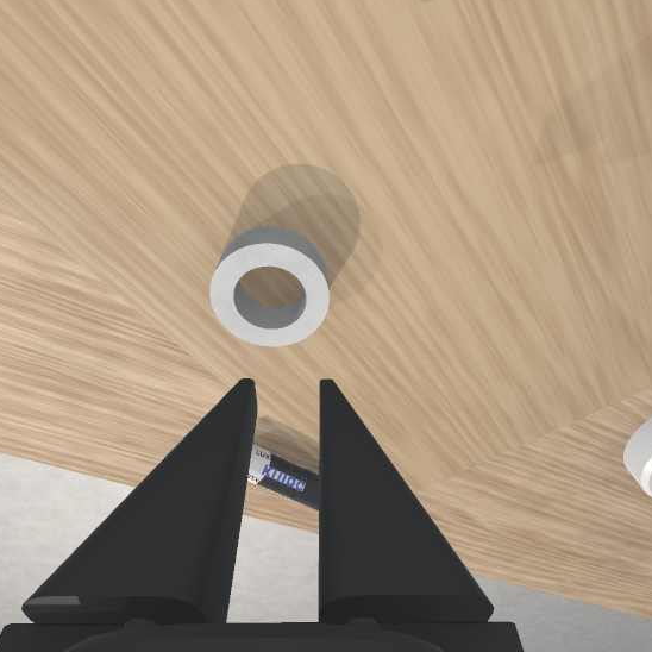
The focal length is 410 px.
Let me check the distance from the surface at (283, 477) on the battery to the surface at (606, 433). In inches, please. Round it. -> 8 inches
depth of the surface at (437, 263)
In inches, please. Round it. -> 8 inches
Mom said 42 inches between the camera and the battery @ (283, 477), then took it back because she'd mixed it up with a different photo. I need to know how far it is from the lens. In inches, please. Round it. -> 10 inches
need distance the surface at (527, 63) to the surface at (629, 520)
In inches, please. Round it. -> 14 inches
